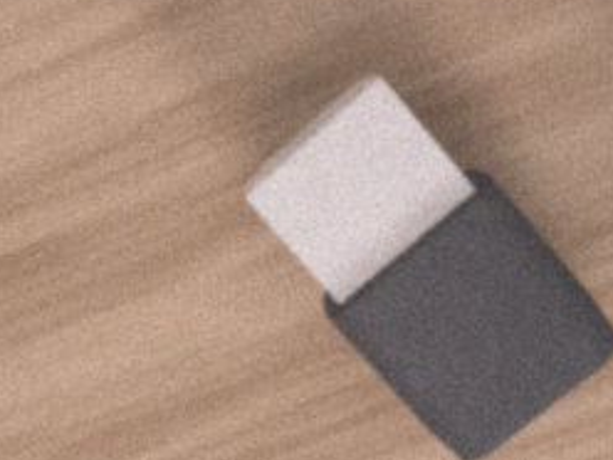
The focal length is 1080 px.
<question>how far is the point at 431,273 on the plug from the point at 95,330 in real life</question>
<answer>4.8 cm</answer>
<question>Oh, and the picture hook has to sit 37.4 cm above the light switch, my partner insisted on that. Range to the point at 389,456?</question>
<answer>15.1 cm</answer>
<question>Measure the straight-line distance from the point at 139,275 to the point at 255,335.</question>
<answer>1.8 cm</answer>
